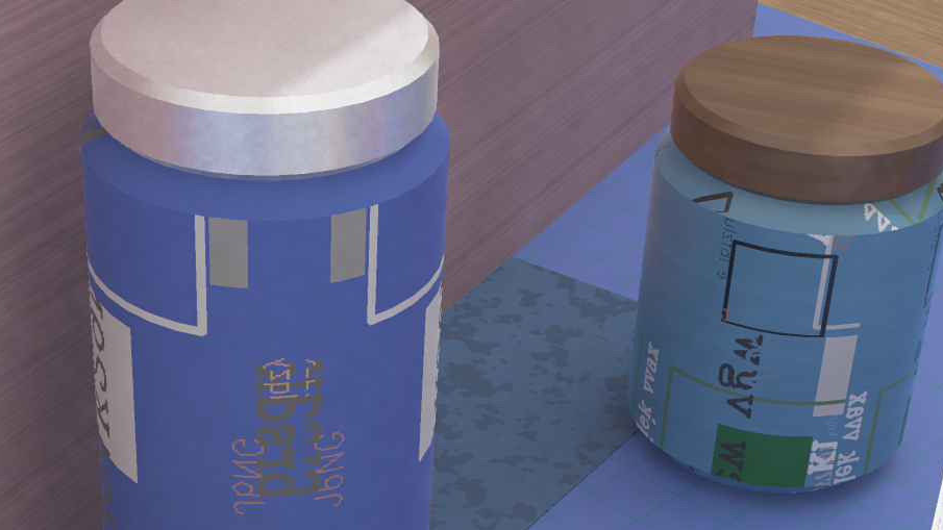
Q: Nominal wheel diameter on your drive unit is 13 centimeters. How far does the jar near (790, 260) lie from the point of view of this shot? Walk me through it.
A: Physical span ≈ 10.9 cm
Opposite edges: (741, 488), (831, 38)
Span in the image = sqrt((831 - 741)^2 + (488 - 38)^2) = 459 px
Focal length ≈ 1990 px
Depth = focal length * physical span / span in the image = 1990 * 10.9 / 459 = 47.3 cm
